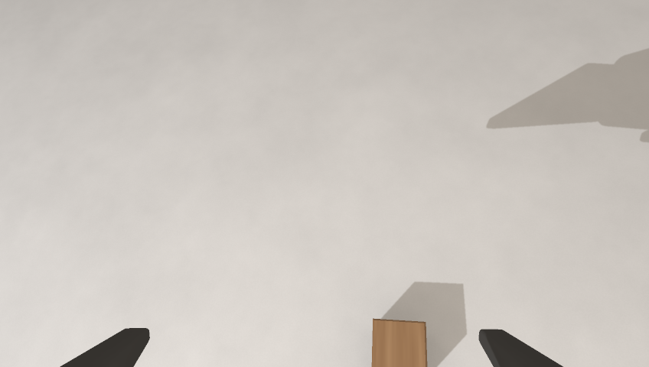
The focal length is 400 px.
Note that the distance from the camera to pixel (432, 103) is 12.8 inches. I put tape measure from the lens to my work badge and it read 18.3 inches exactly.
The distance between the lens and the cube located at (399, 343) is 8.6 inches.
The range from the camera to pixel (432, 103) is 12.8 inches.
